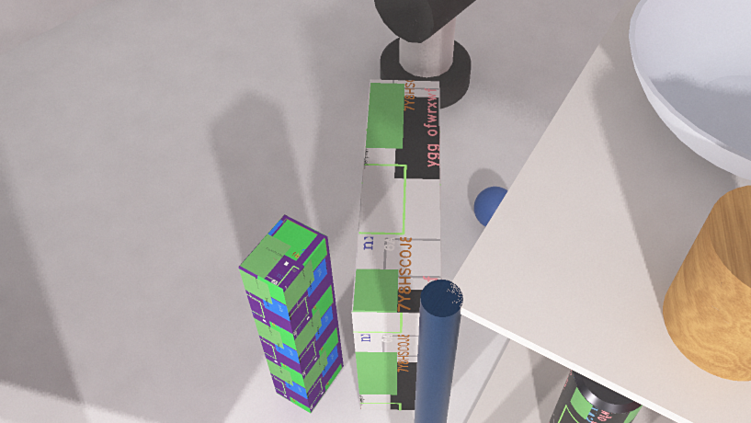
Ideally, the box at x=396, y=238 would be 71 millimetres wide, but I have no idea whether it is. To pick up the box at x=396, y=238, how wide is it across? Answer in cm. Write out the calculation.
Depth ≈ 52.1 cm
Edges: (358, 242), (440, 248)
Size in pixels = sqrt((440 - 358)^2 + (248 - 242)^2) = 82 px
Focal length ≈ 730 px
Real size = depth * size in pixels / focal length = 52.1 * 82 / 730 = 5.9 cm
